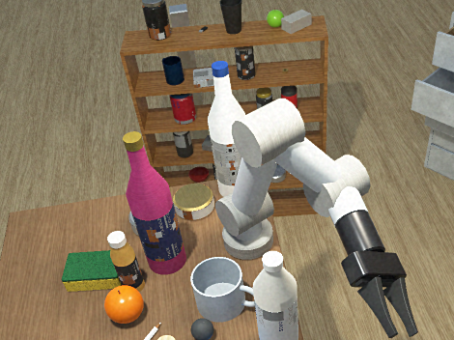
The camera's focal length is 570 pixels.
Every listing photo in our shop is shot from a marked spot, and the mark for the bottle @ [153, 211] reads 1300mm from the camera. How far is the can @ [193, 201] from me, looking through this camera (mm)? 1577mm
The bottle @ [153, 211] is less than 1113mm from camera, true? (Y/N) N
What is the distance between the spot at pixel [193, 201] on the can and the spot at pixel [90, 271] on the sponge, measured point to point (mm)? 340mm
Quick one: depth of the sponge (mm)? 1426mm
